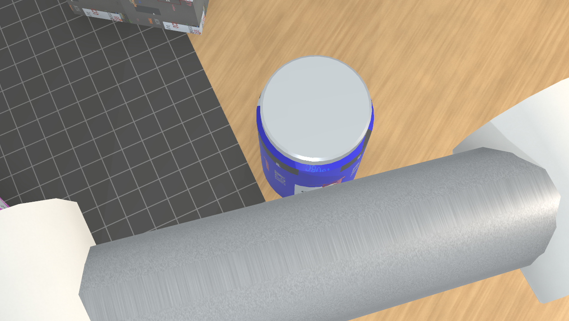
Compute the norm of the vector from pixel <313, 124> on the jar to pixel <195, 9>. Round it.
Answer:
approximately 20 cm
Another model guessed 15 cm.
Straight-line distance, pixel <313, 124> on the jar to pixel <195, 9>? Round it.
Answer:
approximately 20 cm
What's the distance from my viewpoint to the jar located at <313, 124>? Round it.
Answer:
approximately 55 cm
